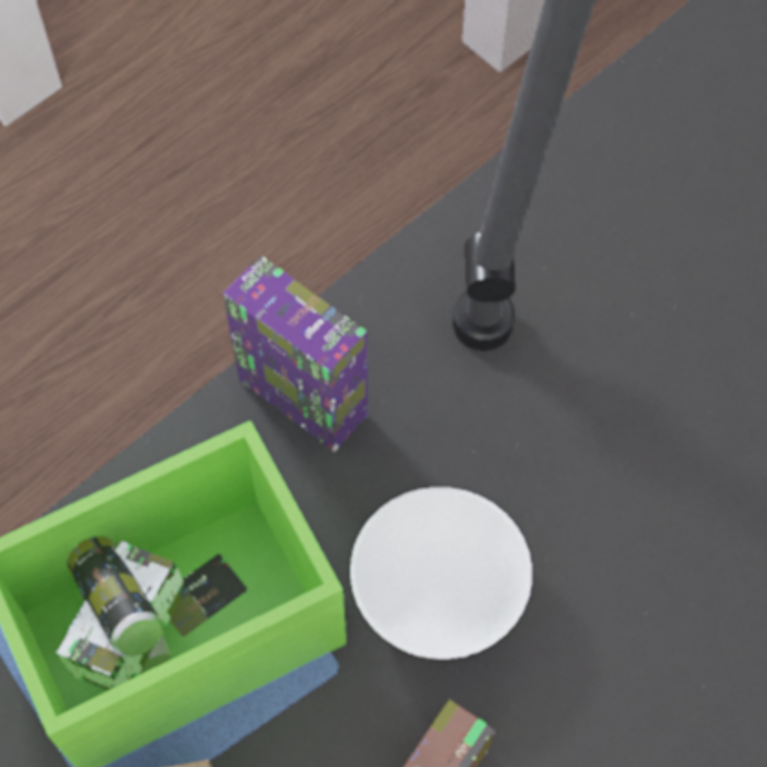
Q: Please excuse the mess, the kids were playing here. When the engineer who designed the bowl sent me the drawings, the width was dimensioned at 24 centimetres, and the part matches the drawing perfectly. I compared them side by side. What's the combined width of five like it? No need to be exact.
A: 120 centimetres.
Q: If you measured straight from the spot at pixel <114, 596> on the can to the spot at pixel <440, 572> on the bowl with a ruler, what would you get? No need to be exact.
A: Roughly 47 centimetres.
